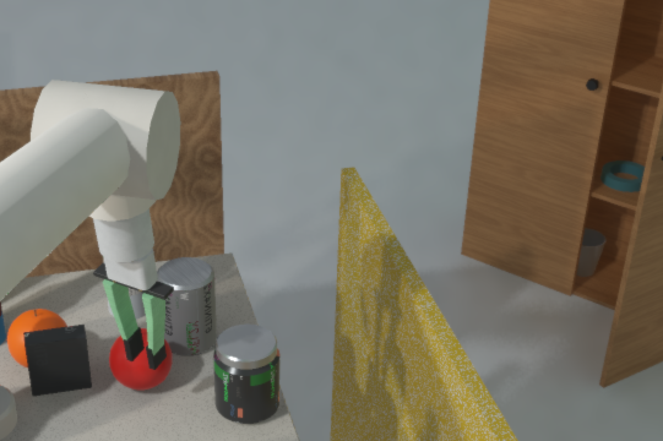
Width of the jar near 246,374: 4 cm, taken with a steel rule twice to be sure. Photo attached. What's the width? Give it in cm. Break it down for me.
Actual span = 4.0 cm, as given
No estimate is needed, so the answer is 4.0 cm.
